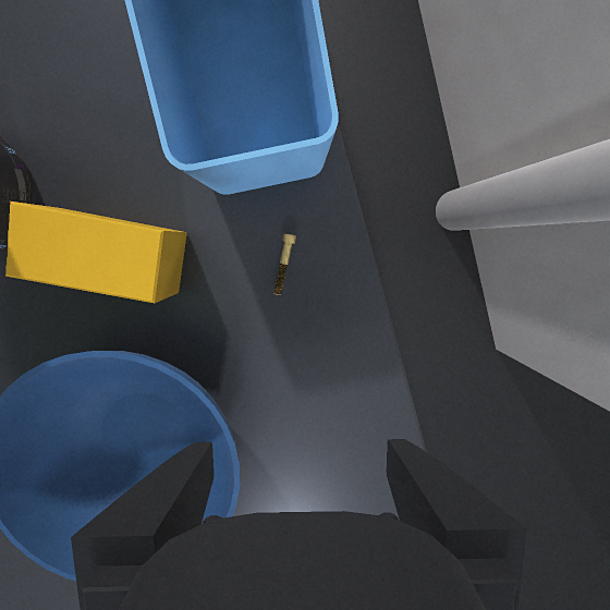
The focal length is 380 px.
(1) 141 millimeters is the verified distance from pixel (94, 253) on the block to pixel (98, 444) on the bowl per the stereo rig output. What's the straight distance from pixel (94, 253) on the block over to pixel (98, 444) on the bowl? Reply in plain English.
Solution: Straight line: 141 millimeters.
